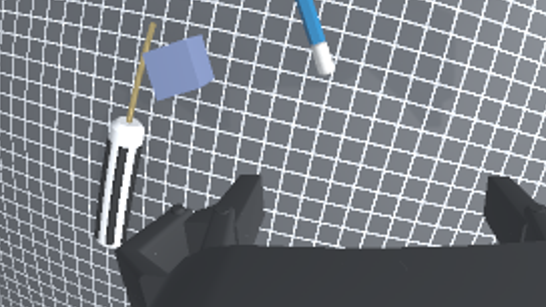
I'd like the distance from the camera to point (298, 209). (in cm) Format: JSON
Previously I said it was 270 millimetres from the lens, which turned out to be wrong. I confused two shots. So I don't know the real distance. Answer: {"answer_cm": 22.6}
